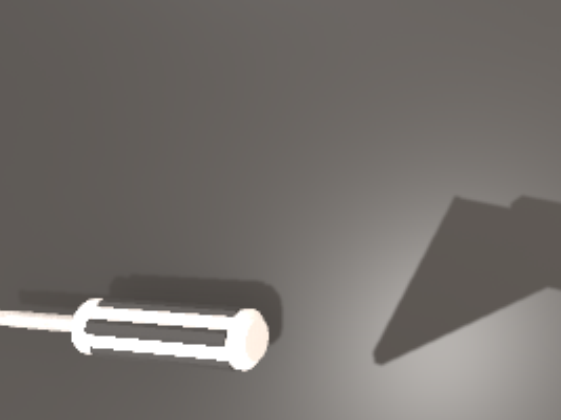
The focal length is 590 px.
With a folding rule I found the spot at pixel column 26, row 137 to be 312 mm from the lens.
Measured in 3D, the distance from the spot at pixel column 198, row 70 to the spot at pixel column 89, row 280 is 120 mm.
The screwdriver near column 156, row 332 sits 260 mm from the camera.
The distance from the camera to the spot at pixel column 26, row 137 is 312 mm.
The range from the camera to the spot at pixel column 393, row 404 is 241 mm.
